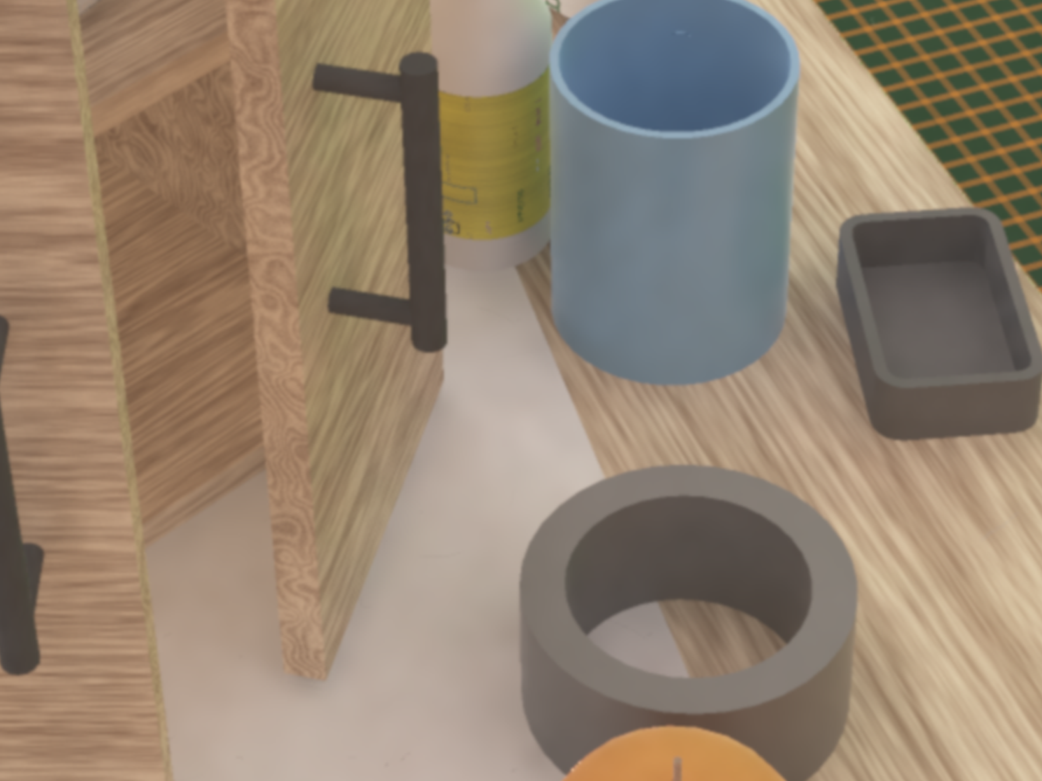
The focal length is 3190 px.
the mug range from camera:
106.6 centimetres
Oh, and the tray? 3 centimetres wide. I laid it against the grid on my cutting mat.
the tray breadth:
3 centimetres
